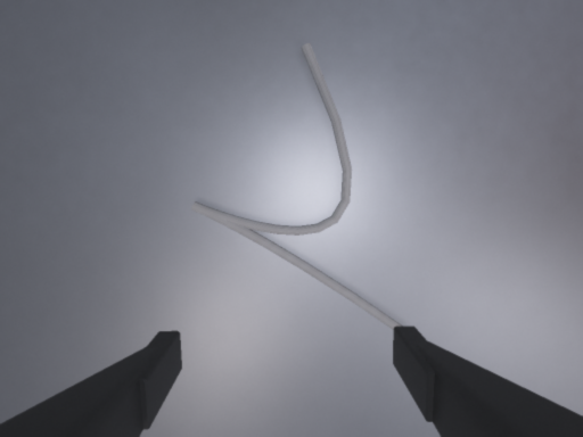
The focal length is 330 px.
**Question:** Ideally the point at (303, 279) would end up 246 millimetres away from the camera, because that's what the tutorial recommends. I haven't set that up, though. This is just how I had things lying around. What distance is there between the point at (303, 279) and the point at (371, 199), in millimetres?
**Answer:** 74 millimetres.

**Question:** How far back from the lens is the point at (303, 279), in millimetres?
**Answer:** 232 millimetres.

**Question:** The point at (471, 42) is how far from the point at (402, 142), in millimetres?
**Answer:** 76 millimetres.

